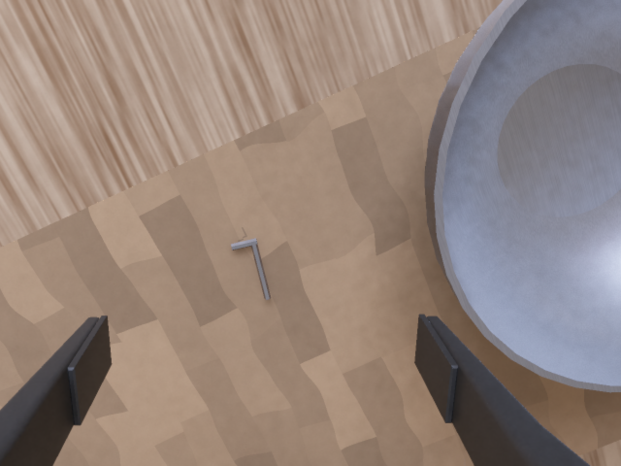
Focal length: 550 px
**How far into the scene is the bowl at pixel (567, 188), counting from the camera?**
It's about 0.275 m away.

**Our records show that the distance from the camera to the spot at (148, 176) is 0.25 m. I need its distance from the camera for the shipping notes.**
That's given as 0.25 m.

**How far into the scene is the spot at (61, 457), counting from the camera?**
0.29 m from the camera.

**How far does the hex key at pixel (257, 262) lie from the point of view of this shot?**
The depth is 0.267 m.

